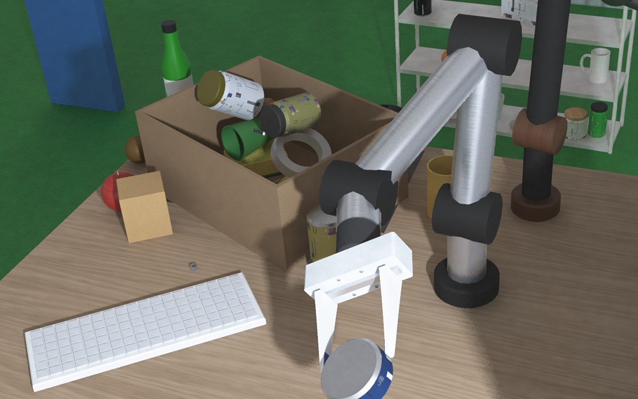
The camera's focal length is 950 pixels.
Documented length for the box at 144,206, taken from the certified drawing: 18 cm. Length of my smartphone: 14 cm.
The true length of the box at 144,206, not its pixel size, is 18 cm.
